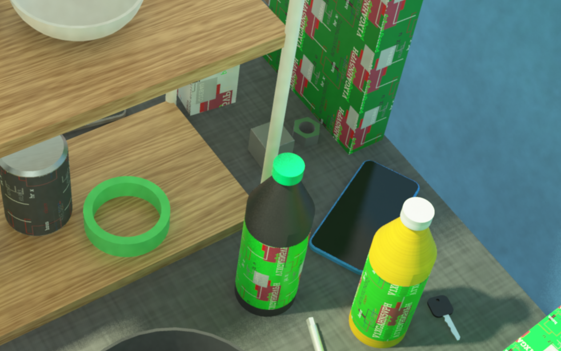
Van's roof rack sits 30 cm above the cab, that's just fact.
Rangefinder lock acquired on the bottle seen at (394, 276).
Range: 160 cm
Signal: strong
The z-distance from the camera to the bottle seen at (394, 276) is 160 cm.
